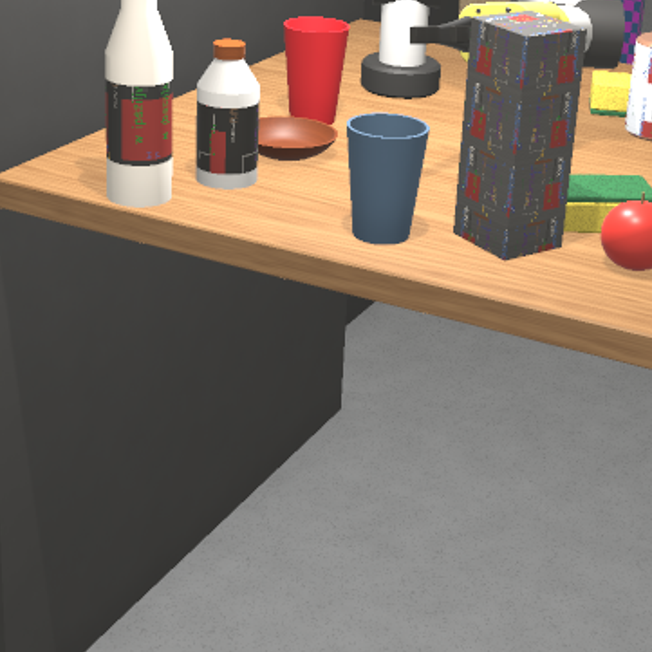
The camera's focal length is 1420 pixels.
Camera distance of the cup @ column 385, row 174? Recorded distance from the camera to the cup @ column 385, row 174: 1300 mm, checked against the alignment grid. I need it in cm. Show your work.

Distance ≈ 130.0 cm (given)
So the depth is 130.0 cm.
